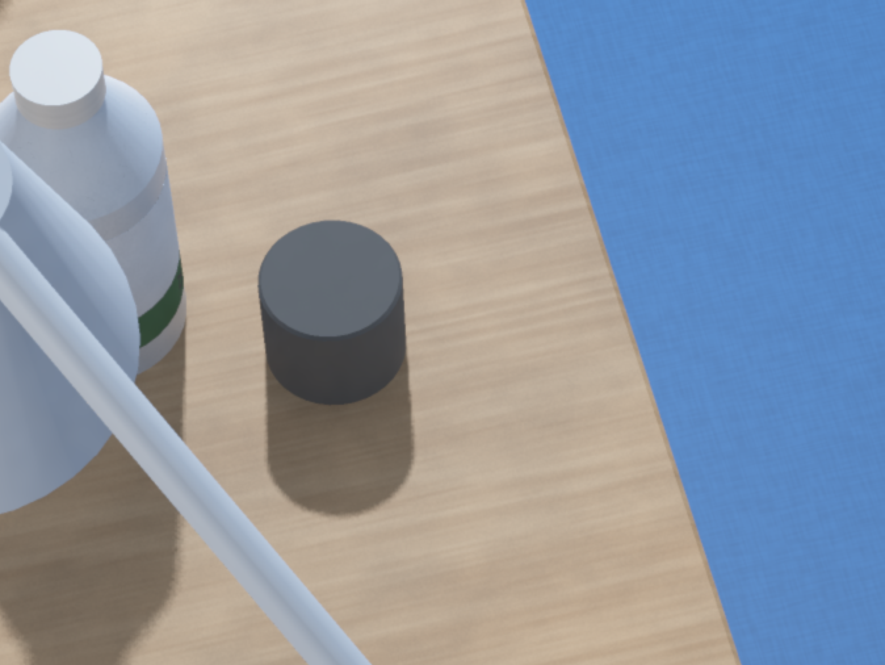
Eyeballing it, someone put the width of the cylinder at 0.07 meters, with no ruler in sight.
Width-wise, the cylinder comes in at 0.05 meters.
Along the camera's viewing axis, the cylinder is 1.26 meters out.
